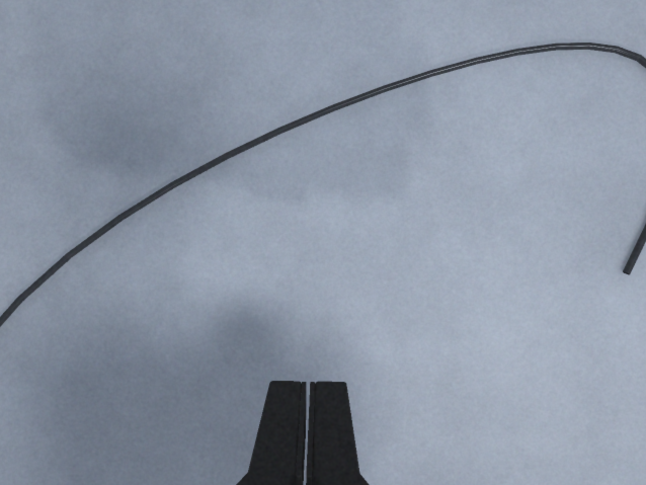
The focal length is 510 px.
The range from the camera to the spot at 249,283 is 23 cm.
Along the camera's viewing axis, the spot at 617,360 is 21.2 cm out.
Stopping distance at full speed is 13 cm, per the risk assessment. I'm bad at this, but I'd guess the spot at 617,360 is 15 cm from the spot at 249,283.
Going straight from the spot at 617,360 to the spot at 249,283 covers 16.2 cm.
